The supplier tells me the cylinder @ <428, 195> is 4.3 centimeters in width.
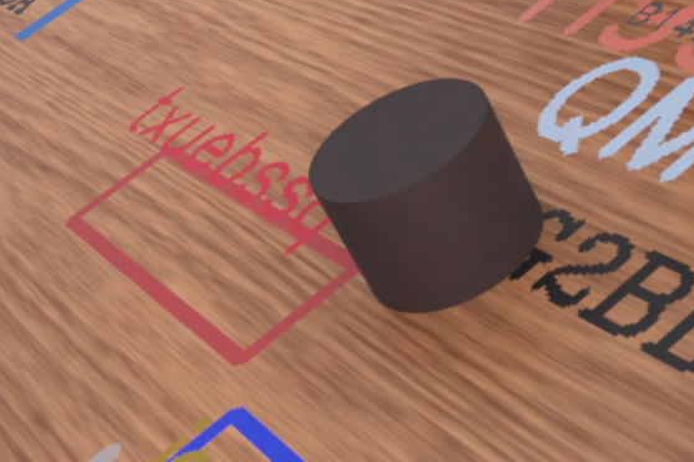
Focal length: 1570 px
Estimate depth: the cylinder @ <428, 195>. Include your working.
Physical span ≈ 4.3 cm (as stated)
Endpoints: (343, 240), (515, 154)
Span in the image = sqrt((515 - 343)^2 + (240 - 154)^2) = 192 px
Depth = focal length * physical span / span in the image = 1570 * 4.3 / 192 = 35.2 cm
